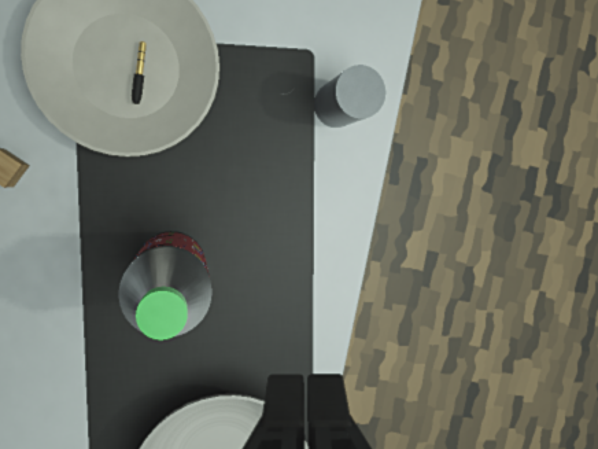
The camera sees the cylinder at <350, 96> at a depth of 43.4 centimetres.
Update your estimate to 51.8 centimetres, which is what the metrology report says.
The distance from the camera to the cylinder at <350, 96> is 51.8 centimetres.
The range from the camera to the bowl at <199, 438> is 60.1 centimetres.
